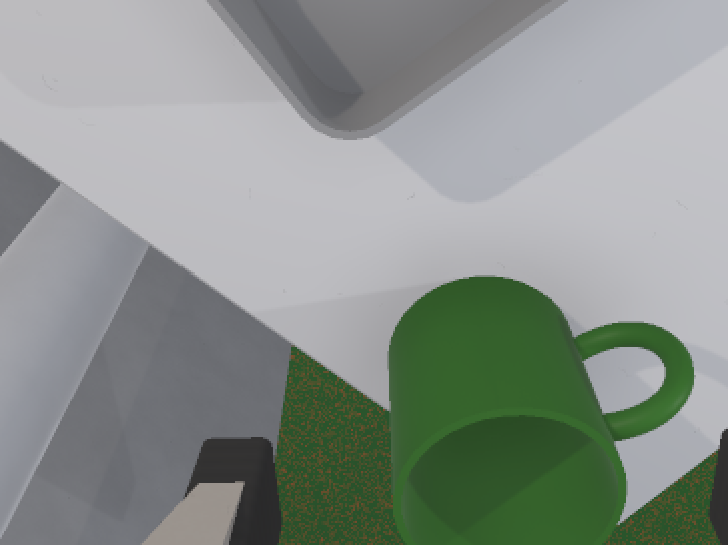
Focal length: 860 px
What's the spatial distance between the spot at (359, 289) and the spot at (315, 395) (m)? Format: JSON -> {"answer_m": 0.847}
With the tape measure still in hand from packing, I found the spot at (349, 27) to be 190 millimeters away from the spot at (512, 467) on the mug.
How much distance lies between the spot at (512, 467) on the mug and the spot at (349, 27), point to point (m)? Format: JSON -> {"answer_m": 0.19}
